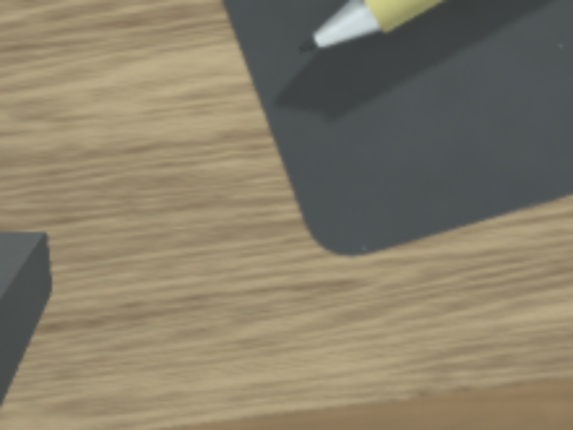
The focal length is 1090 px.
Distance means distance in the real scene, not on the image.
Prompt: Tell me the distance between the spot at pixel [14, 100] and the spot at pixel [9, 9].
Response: 3.2 cm

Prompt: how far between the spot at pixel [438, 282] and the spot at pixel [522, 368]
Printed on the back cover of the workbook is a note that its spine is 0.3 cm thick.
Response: 5.1 cm

